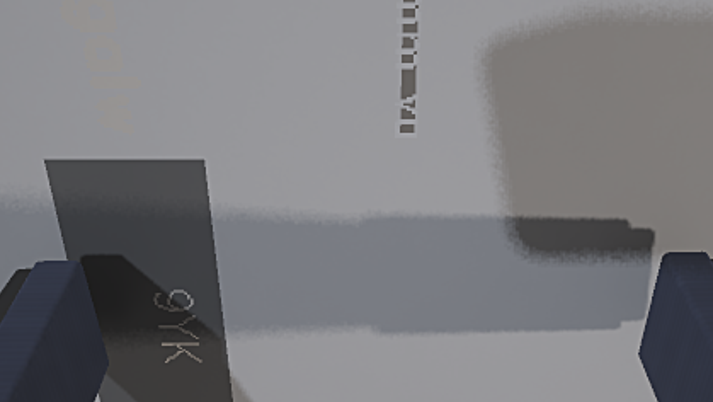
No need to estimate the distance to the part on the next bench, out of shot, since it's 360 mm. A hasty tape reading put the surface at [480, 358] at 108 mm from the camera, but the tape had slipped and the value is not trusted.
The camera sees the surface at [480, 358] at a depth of 117 mm.
